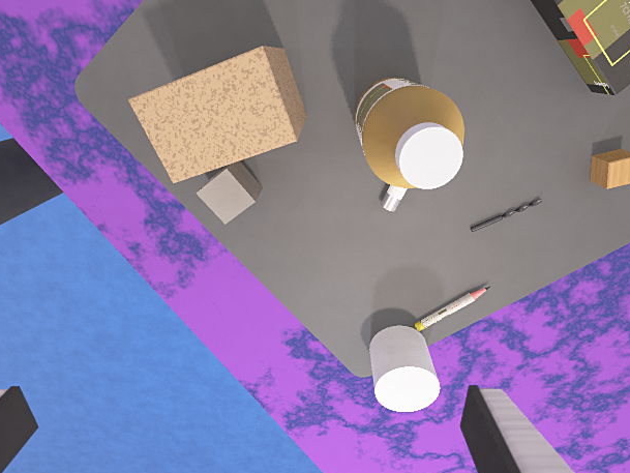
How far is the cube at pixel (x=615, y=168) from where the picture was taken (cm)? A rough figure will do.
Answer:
About 28 centimeters
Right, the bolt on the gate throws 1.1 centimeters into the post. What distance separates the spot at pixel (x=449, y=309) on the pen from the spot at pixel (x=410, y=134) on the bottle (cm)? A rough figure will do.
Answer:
About 25 centimeters
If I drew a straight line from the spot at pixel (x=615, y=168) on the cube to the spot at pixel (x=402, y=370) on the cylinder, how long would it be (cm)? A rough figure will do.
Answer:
About 25 centimeters
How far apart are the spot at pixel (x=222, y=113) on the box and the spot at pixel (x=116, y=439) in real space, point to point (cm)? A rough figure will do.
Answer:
About 235 centimeters
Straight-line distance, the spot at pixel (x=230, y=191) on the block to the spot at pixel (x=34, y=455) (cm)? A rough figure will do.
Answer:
About 267 centimeters
